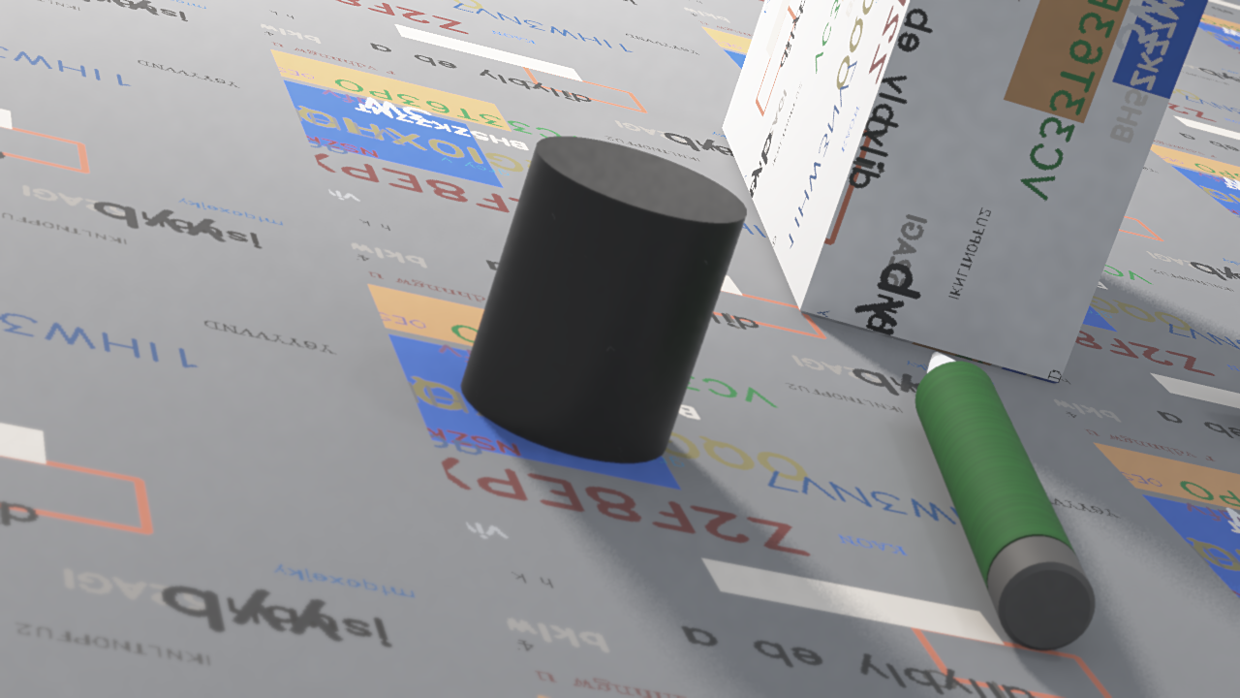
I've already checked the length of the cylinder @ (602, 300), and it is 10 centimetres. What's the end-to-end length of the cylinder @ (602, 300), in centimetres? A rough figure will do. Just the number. 10
